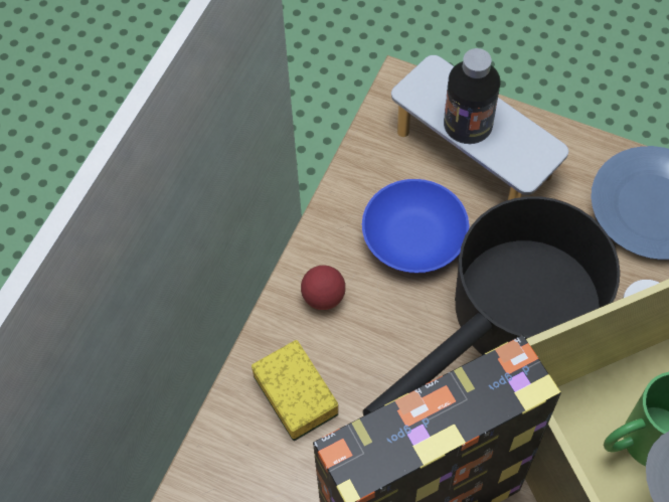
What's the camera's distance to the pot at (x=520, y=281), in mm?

1292 millimeters

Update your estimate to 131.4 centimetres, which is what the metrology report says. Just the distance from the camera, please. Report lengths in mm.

1314 millimeters

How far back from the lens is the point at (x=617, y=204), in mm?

1358 millimeters

